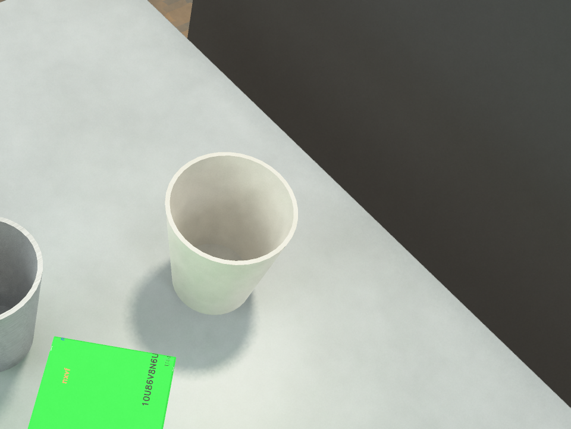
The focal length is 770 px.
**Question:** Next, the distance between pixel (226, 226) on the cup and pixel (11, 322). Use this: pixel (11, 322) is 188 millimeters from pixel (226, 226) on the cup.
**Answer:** 188 millimeters

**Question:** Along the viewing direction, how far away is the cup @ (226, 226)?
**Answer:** 588 millimeters

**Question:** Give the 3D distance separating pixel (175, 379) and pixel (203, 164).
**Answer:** 153 millimeters

